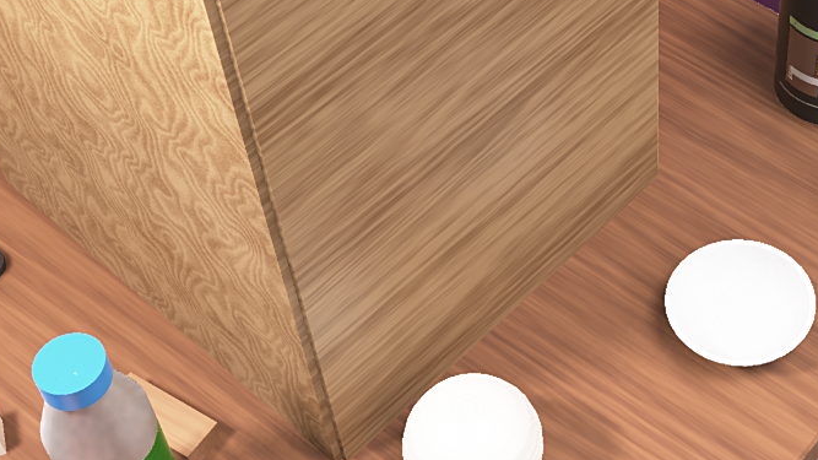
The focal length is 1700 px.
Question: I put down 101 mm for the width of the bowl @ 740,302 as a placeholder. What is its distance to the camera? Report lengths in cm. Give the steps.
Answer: Real size ≈ 7.8 cm
Edges: (665, 303), (814, 303)
Size in pixels = 814 − 665 = 149 px
Depth = focal length × real size ÷ size in pixels = 1700 × 7.8 ÷ 149 = 89.0 cm
